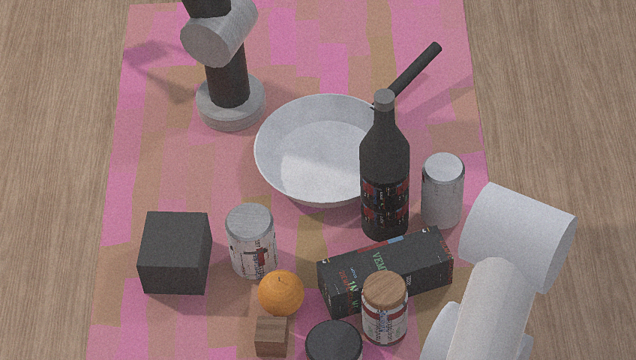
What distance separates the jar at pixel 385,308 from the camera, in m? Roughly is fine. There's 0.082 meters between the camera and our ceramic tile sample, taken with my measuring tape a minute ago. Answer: 1.6
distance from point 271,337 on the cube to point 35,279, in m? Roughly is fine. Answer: 1.2
